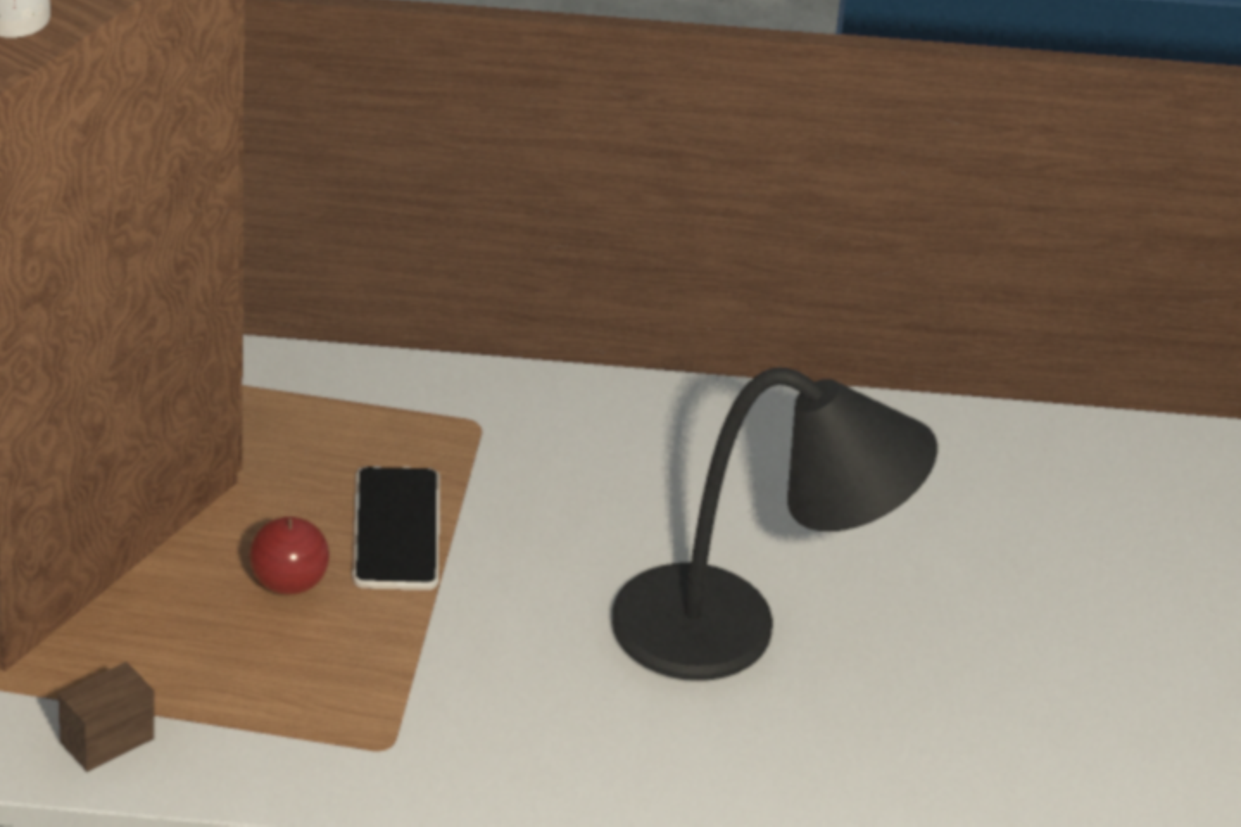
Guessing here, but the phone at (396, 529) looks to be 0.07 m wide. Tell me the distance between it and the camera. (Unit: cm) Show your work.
Actual size ≈ 7.2 cm
Edges: (356, 527), (437, 528)
Size in pixels = sqrt((437 - 356)^2 + (528 - 527)^2) = 81 px
Focal length ≈ 4010 px
Distance = focal length * actual size / size in pixels = 4010 * 7.2 / 81 = 356.4 cm
